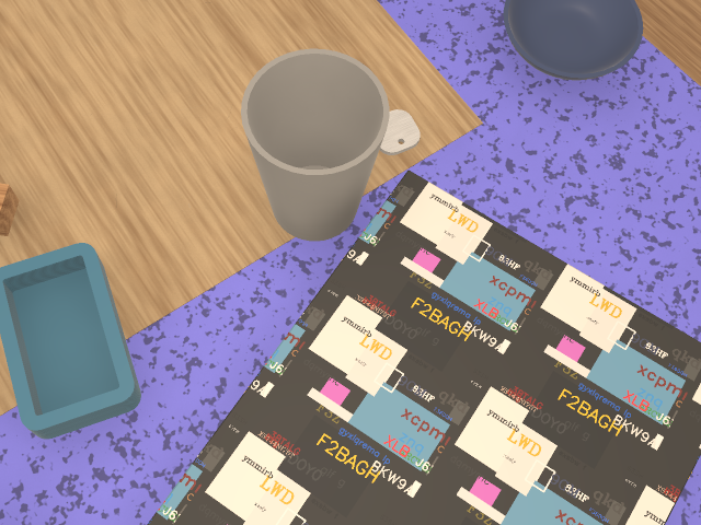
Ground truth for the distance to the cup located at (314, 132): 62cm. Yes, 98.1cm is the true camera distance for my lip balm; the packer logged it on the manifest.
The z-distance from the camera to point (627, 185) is 66.3cm.
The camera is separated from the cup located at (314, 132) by 62cm.
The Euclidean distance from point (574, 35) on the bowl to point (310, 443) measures 39.1cm.
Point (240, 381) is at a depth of 59.4cm.
